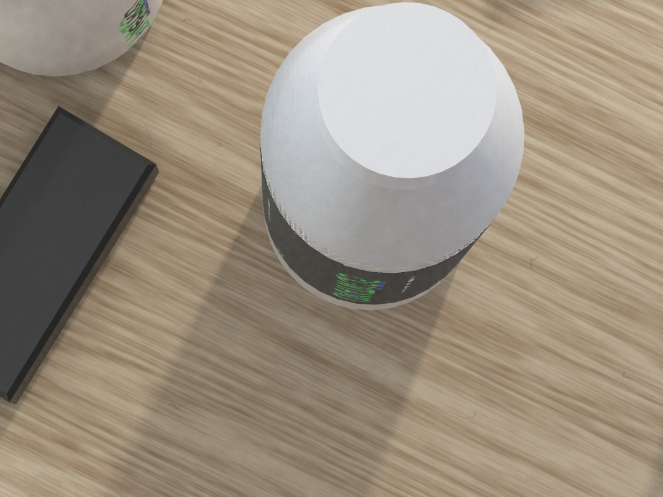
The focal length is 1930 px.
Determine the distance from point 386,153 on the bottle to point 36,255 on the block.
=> around 14.2cm
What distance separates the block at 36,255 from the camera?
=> around 44cm
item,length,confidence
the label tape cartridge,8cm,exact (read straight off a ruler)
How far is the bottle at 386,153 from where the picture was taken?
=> around 32.2cm
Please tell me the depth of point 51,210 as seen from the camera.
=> around 44.2cm
